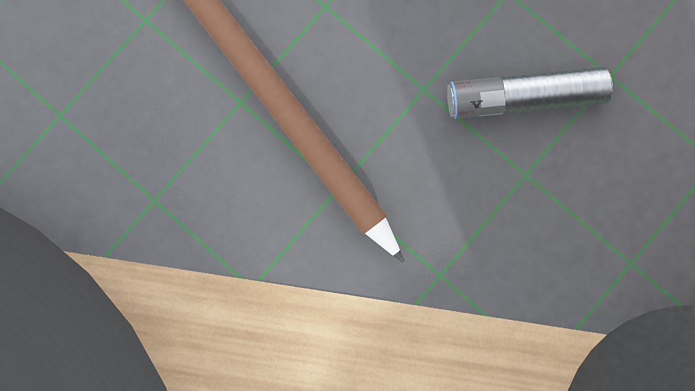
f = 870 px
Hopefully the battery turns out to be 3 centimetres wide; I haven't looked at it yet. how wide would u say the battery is 1 centimetre
